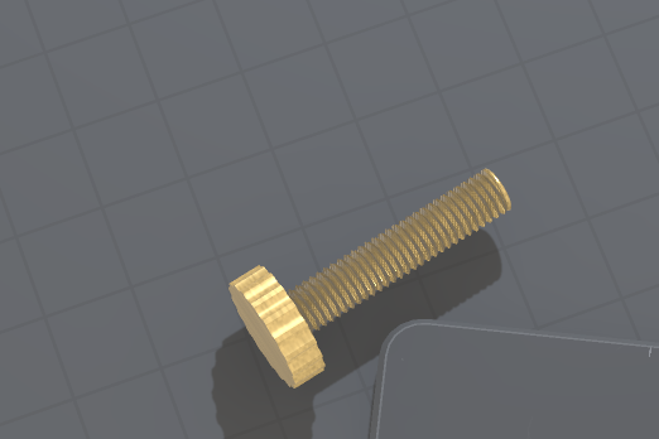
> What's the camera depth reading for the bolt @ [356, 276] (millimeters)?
725
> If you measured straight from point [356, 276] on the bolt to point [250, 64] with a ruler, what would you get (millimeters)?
70
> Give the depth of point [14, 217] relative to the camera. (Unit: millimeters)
750
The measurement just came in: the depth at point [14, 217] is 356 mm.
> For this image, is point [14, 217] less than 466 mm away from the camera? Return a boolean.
true
